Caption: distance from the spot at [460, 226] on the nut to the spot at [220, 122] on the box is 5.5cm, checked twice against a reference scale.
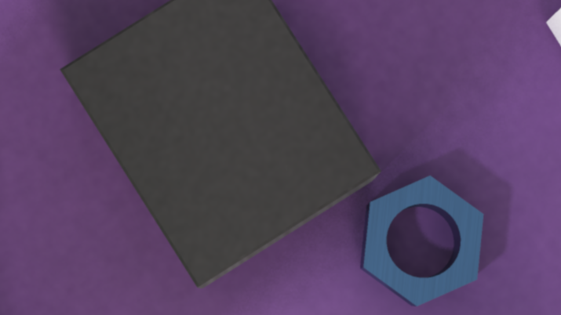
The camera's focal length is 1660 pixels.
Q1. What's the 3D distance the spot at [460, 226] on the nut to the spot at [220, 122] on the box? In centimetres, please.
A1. 5.5cm

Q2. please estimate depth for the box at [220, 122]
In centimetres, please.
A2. 32.3cm

